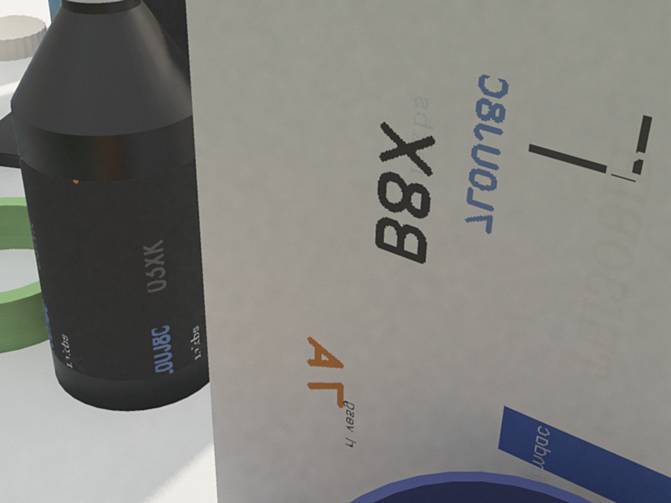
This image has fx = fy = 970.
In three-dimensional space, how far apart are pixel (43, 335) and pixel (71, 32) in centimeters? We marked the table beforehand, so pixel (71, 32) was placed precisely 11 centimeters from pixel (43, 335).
11 centimeters
